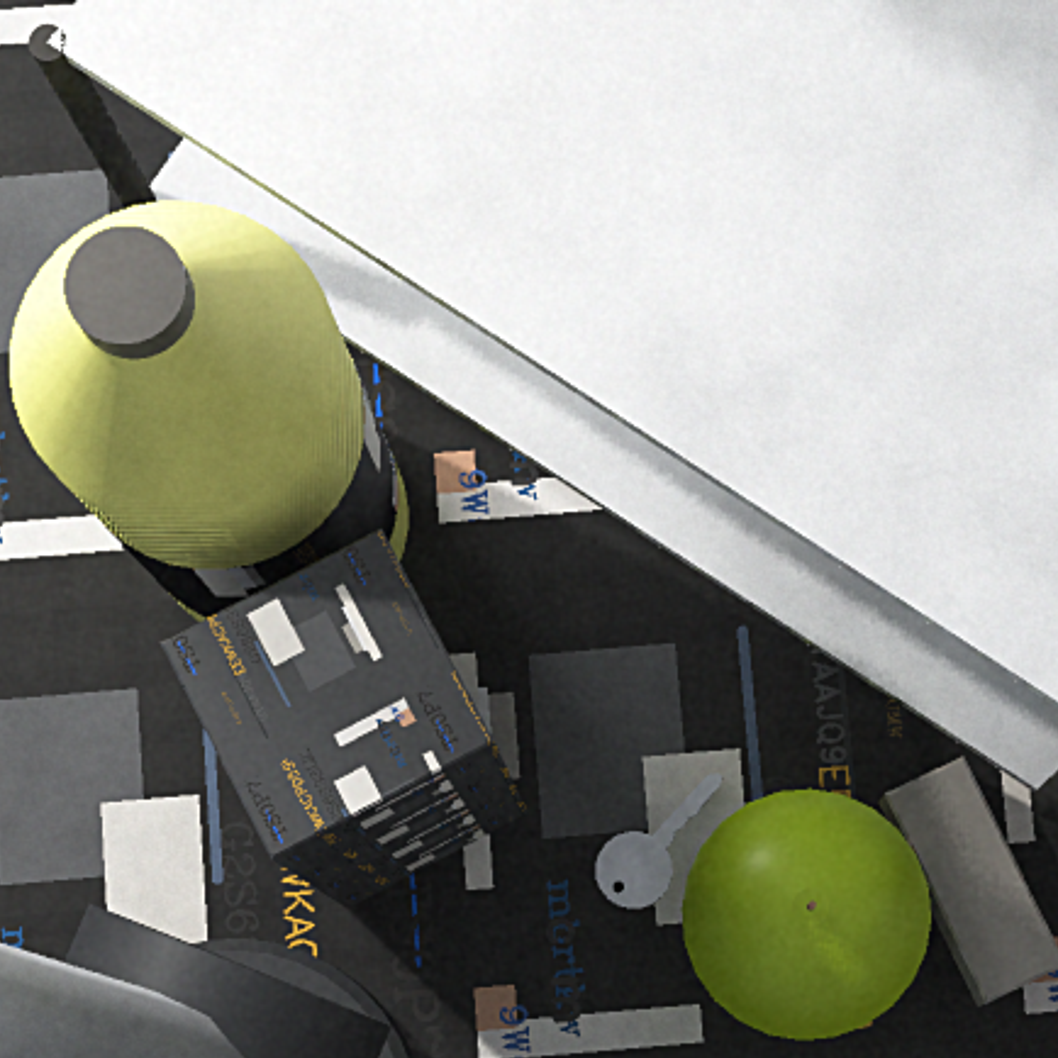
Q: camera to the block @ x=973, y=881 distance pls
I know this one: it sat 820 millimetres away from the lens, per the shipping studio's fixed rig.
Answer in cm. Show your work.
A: Depth = 82.0 cm (as stated)
So the depth is 82.0 cm.
